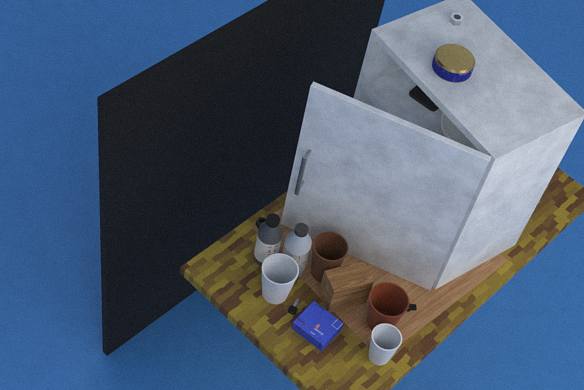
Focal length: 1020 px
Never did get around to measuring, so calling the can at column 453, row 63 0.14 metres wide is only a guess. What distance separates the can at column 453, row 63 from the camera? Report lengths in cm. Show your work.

Actual size ≈ 8.2 cm
Edge pixels: (434, 55), (472, 70)
Apparent size = √((472 - 434)² + (70 - 55)²) = 41 px
Depth = focal length × actual size / apparent size = 1020 × 8.2 / 41 = 204.0 cm
